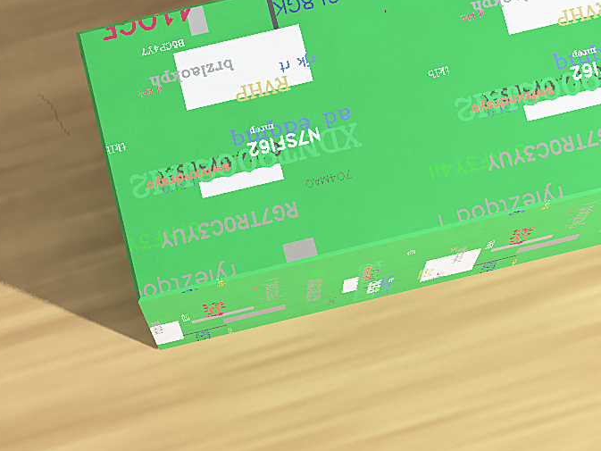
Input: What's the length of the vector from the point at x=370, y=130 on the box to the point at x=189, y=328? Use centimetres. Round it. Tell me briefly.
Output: roughly 8 cm
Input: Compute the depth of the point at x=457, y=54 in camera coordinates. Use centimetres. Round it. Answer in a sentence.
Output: I'd estimate 47 cm.
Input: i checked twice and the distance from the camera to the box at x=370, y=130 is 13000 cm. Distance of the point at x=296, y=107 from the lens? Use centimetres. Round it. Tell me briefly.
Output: 47 cm from the camera.
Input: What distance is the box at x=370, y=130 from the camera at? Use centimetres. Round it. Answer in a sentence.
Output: I think there's been a mix-up: it looks like 47 cm, not 13000 cm.
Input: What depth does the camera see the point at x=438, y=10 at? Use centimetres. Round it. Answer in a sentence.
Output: It's about 47 cm away.
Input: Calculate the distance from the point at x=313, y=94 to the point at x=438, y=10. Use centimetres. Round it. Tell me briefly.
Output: Somewhere around 3 cm.
